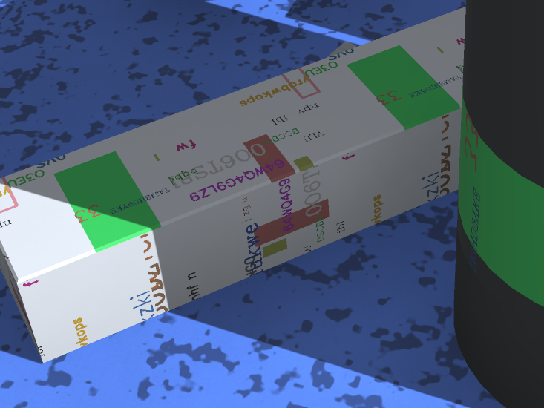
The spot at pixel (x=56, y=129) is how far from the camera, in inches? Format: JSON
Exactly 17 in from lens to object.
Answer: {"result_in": 17}
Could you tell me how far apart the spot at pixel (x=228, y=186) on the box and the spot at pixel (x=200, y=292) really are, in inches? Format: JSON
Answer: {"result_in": 1.5}
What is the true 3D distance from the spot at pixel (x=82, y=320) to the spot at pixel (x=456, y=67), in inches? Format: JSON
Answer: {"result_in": 5.5}
